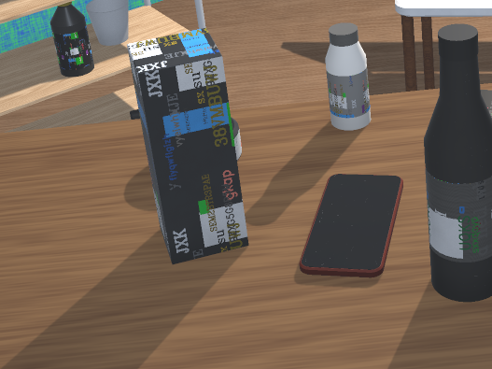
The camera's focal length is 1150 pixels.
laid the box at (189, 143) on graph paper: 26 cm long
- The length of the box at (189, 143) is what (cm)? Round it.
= 26
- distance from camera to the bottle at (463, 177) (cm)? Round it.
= 114
